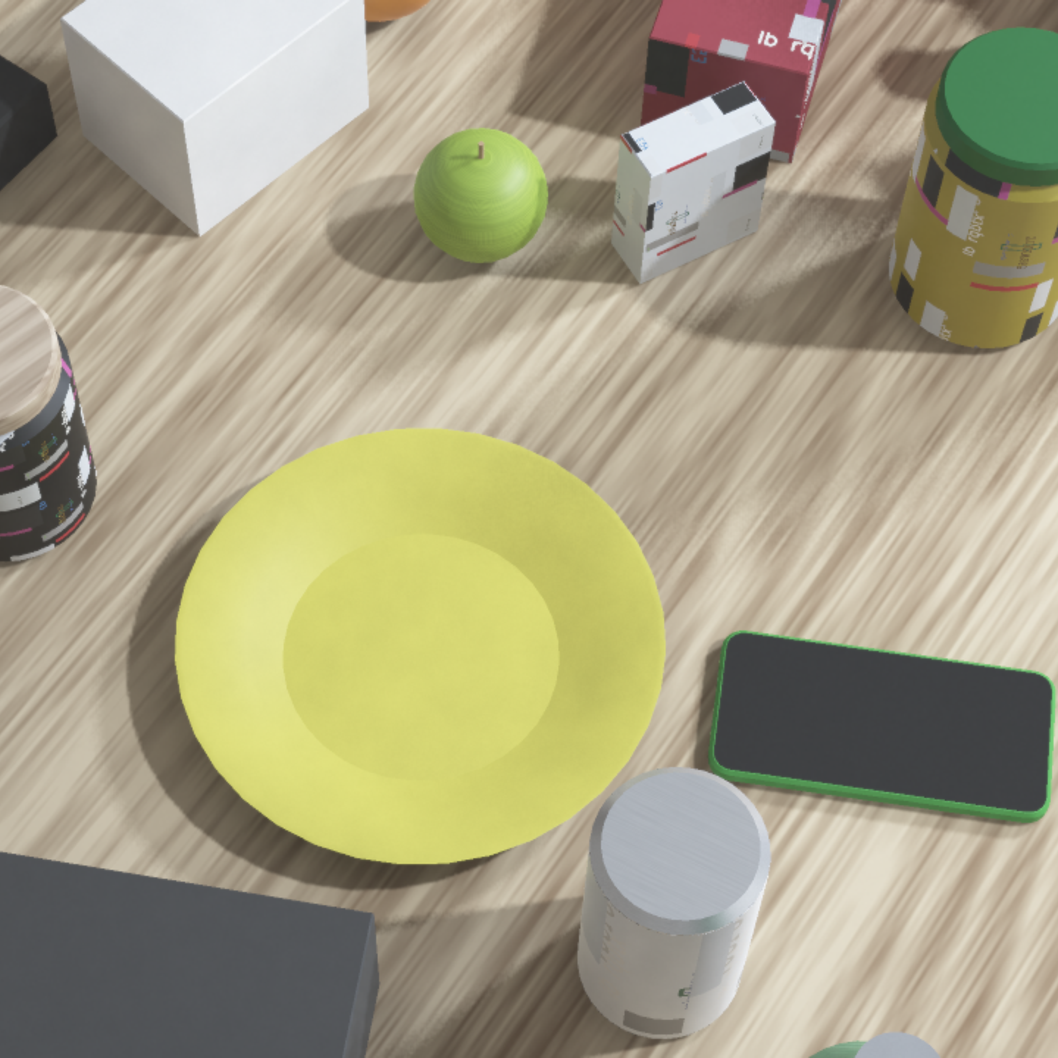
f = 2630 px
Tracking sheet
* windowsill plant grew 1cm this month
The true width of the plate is 20.6cm.
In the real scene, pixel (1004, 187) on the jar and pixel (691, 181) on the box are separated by 14.4cm, point to point.
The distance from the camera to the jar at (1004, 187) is 110.6cm.
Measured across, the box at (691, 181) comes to 7.9cm.
